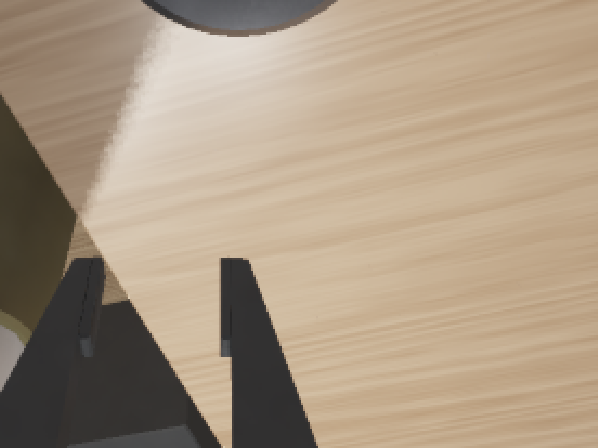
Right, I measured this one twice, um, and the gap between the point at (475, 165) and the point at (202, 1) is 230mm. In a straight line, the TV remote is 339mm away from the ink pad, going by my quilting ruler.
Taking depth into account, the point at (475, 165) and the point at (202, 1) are 230mm apart.
